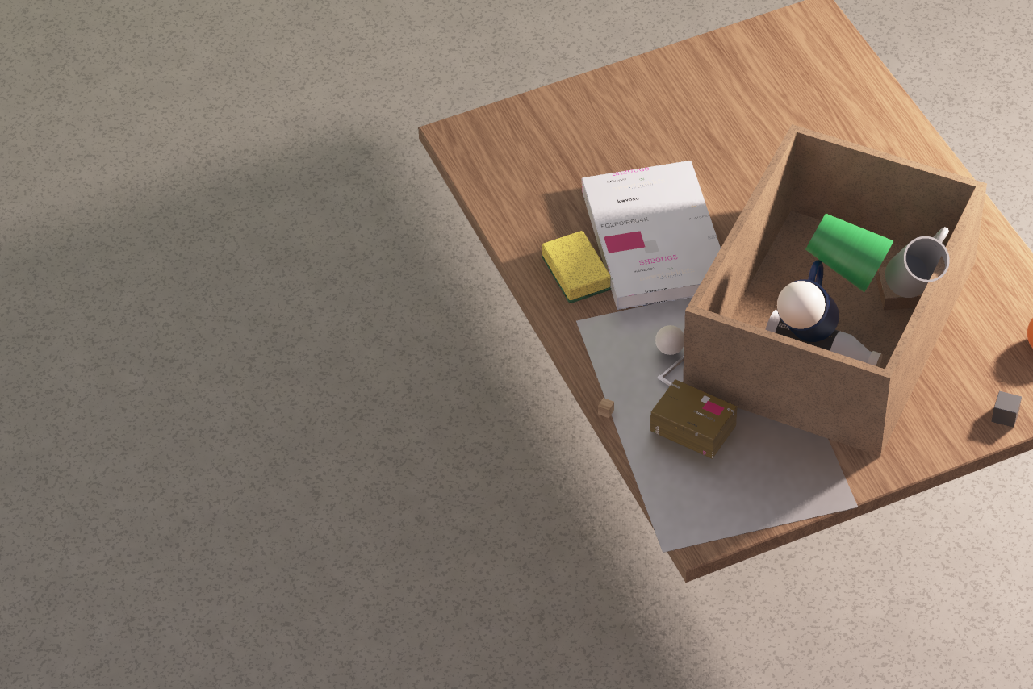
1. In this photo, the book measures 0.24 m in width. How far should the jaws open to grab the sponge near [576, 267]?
Approx. 0.1 m.
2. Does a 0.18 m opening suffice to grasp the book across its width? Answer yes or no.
No.
